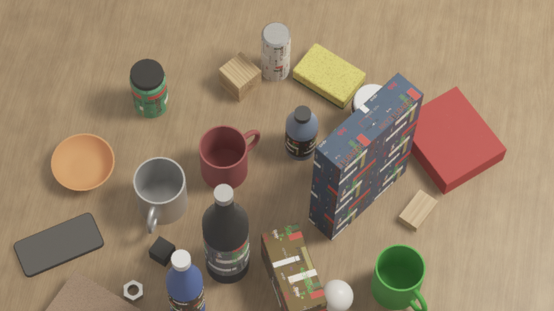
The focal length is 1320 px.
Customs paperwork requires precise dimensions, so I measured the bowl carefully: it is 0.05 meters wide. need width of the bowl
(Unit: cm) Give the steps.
Actual span = 5.0 cm (given)
Answer: 5.0 cm
